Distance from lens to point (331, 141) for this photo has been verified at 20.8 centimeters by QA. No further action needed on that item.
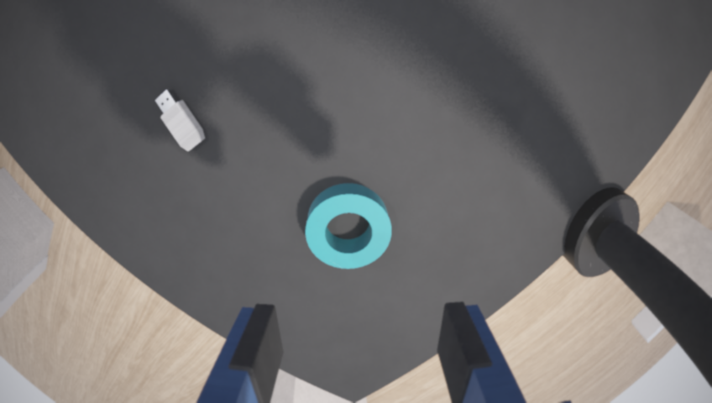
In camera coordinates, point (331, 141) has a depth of 20.8 centimeters.
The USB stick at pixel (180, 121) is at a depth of 18.6 centimeters.
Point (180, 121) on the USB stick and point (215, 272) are 12.7 centimeters apart.
